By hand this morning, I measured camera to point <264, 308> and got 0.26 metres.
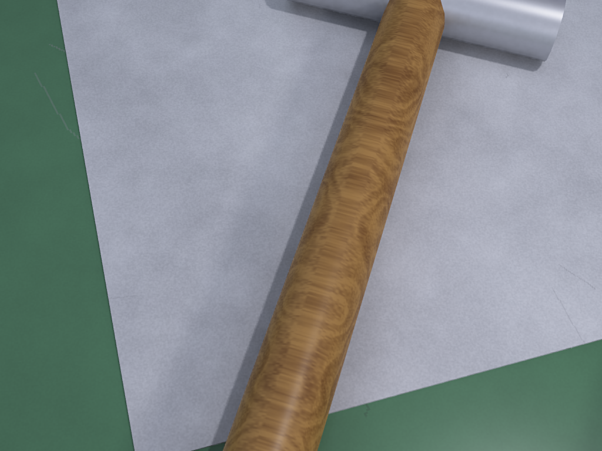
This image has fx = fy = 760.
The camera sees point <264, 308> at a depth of 0.26 metres.
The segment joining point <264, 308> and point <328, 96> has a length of 0.1 metres.
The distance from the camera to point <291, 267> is 0.25 metres.
